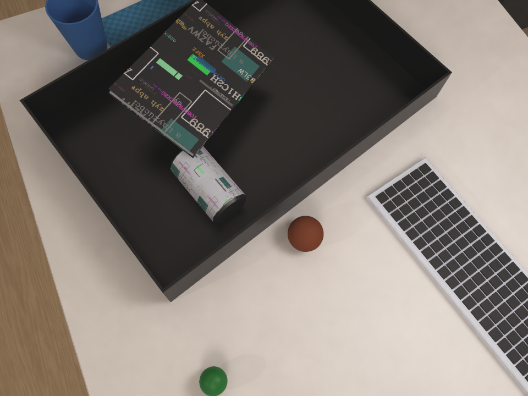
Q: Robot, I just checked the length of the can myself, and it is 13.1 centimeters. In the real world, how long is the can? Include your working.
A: Actual size ≈ 13.1 cm (from the question)
So the length is 13.1 cm.
